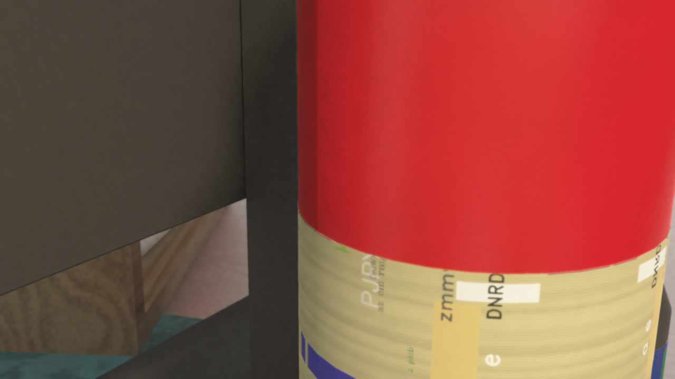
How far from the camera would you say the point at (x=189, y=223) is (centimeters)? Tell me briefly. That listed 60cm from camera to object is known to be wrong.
About 60.4cm.
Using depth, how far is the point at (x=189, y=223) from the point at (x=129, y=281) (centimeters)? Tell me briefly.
I'd say 16.7cm.
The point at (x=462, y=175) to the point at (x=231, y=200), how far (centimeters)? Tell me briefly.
Around 18.6cm.
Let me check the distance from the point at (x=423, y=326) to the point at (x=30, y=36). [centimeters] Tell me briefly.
Somewhere around 14.7cm.
